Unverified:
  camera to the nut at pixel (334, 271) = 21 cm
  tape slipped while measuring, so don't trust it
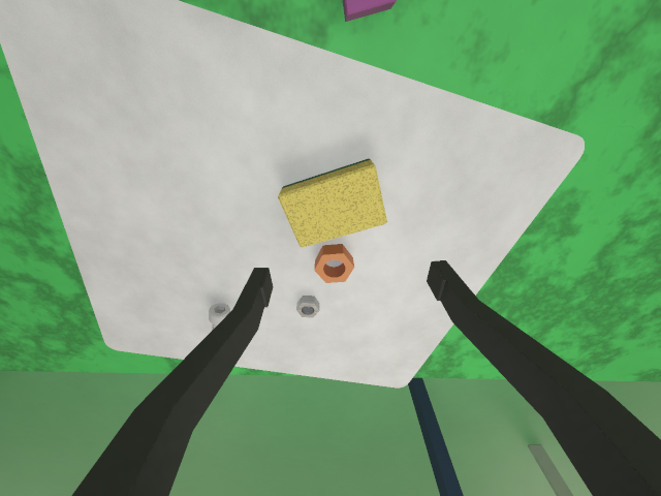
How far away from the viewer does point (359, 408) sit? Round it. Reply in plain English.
Roughly 178 cm from the viewpoint.
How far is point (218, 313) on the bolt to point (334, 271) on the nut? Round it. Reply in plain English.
Just about 15 cm.
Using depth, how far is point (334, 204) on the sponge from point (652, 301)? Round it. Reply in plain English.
About 46 cm, straight-line.
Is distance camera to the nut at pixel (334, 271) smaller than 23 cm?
no
